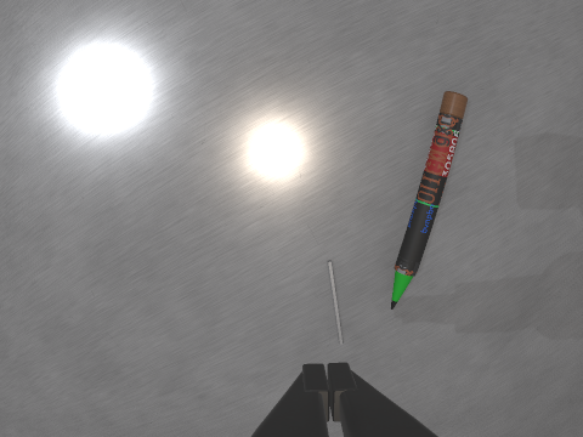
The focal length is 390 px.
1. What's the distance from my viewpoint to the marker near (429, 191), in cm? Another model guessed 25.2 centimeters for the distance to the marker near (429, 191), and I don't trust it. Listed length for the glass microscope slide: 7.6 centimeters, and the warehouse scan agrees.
21.1
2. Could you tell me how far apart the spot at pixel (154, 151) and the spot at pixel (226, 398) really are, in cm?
17.7
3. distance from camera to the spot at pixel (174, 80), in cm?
19.6
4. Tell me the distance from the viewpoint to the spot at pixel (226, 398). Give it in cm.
25.6
